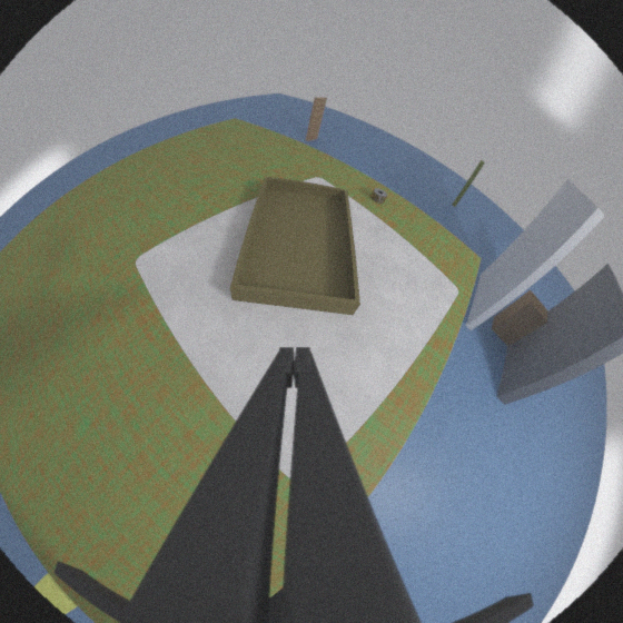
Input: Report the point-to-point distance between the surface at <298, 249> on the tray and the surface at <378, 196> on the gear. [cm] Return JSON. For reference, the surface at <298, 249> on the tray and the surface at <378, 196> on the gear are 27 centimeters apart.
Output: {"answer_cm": 27}
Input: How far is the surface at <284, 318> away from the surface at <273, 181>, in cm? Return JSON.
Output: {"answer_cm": 31.1}
